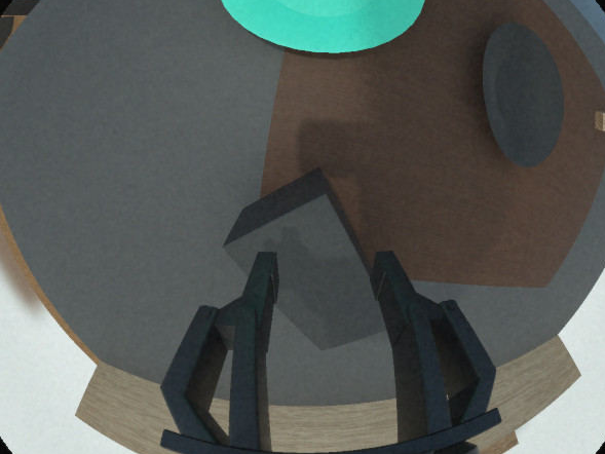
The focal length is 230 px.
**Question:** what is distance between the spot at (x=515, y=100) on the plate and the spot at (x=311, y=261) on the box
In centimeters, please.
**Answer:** 27 centimeters.

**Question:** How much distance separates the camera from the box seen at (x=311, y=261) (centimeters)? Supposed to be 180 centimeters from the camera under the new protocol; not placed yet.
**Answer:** 16.4 centimeters.

